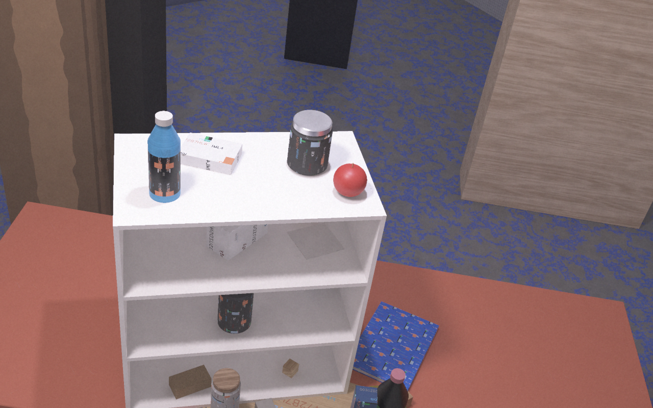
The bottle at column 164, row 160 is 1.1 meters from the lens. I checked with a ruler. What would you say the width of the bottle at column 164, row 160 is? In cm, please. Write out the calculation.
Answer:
Distance from the camera = 110.0 cm, as given
Edges: (148, 157), (180, 157)
Size in pixels = 180 − 148 = 32 px
Focal length ≈ 760 px
Physical size = distance from the camera × size in pixels ÷ focal length = 110.0 × 32 ÷ 760 = 4.6 cm
